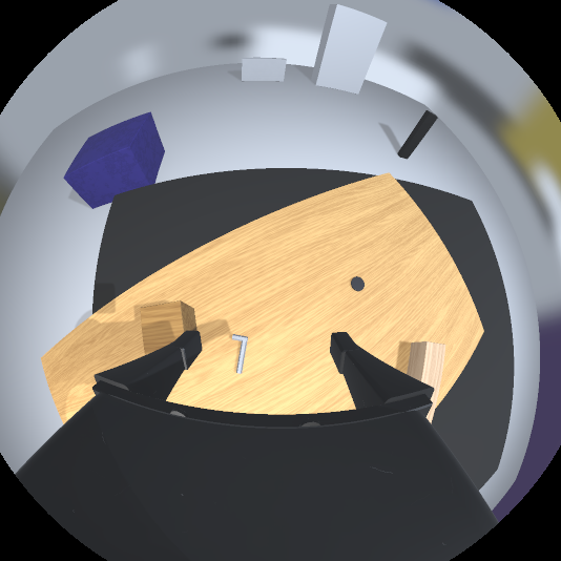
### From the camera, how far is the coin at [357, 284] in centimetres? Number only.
22.8

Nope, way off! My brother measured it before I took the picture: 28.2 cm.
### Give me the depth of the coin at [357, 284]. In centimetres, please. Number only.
28.2

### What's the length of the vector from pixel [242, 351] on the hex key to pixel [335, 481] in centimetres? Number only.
22

